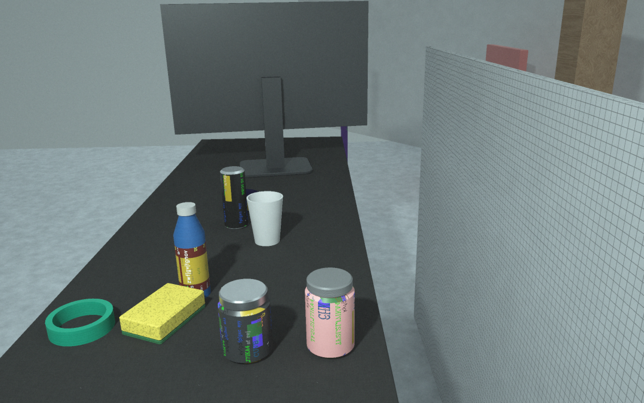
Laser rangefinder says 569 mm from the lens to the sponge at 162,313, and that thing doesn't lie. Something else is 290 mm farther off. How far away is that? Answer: 859 mm
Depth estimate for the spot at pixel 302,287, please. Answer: 663 mm
